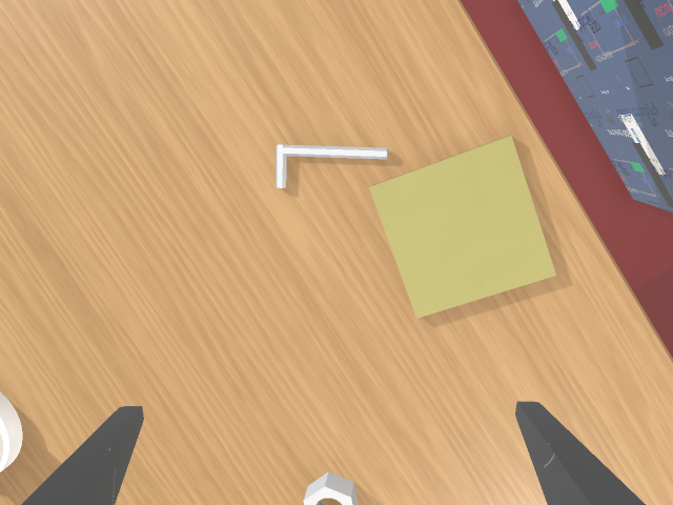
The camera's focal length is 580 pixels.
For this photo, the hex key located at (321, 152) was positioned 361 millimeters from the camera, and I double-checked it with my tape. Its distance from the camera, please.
361 millimeters.
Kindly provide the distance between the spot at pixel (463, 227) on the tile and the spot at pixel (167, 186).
194 millimeters.
